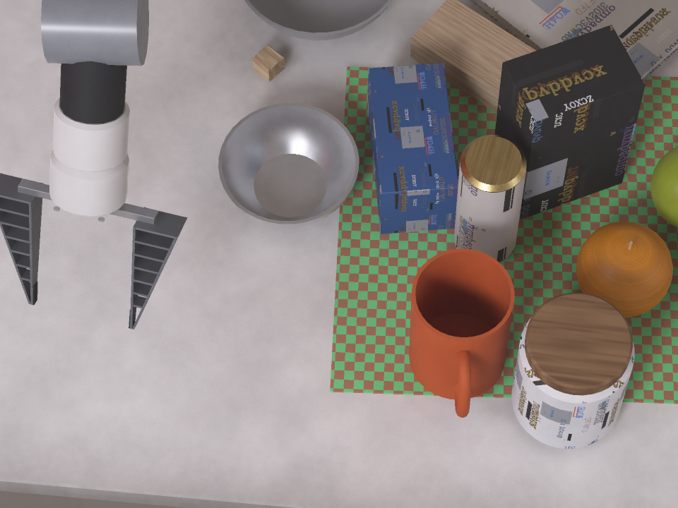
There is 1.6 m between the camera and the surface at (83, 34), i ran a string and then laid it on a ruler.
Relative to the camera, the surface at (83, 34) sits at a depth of 1.6 m.
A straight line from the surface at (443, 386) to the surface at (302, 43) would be 0.47 m long.
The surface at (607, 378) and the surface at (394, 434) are 0.25 m apart.
